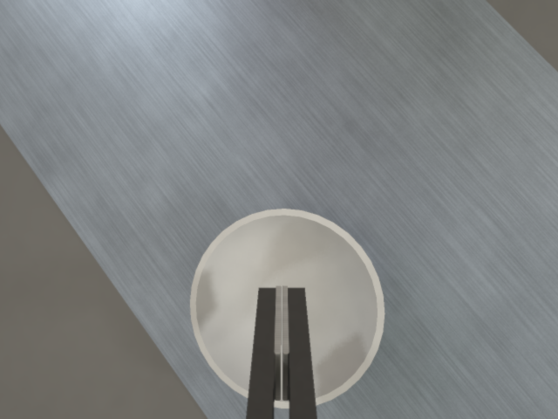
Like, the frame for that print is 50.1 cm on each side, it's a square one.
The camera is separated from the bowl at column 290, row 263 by 21 cm.
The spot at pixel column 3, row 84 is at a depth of 25.5 cm.
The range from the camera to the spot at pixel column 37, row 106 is 24.9 cm.
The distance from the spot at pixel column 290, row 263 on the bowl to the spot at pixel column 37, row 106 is 18.4 cm.
